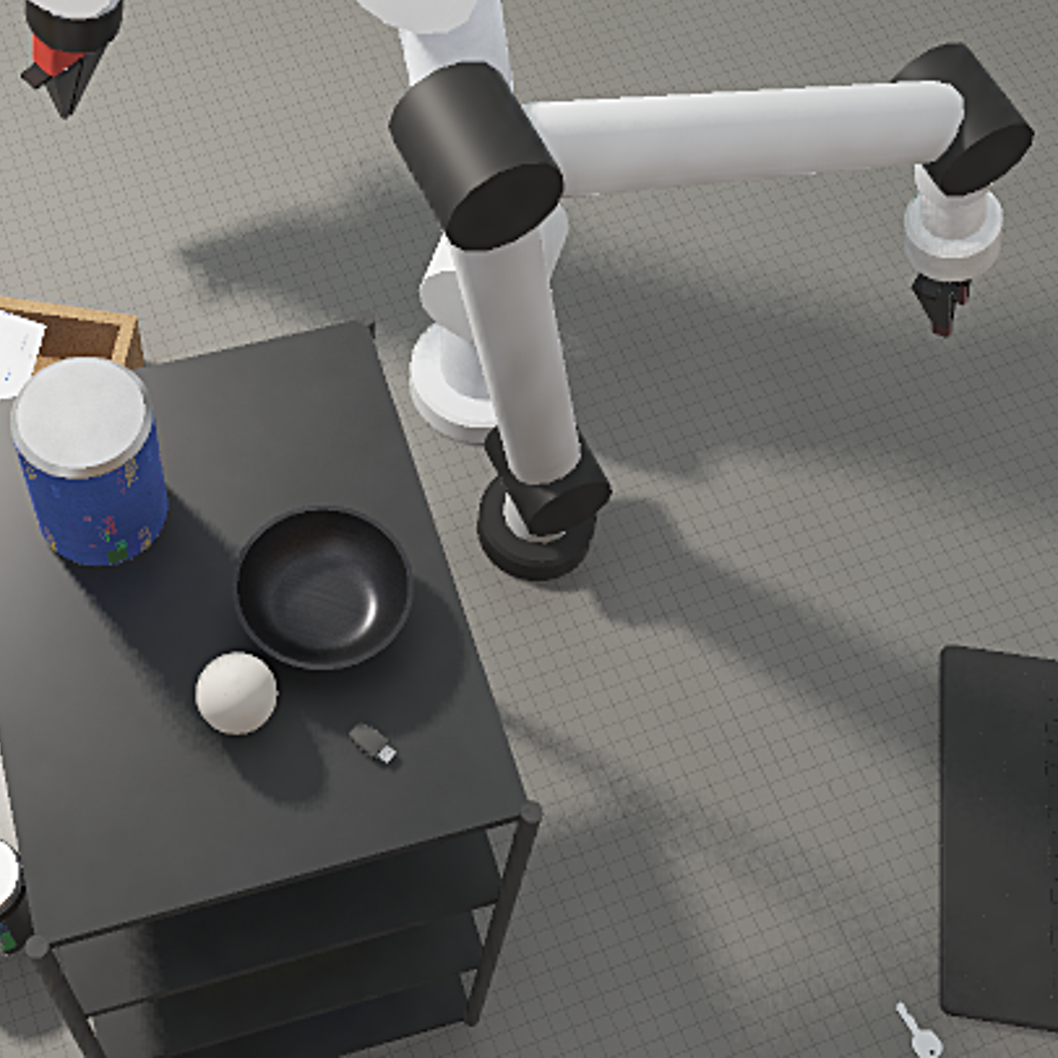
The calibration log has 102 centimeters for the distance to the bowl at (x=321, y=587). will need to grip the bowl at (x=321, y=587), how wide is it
~9.8 centimeters
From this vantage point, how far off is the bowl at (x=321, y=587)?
102 centimeters
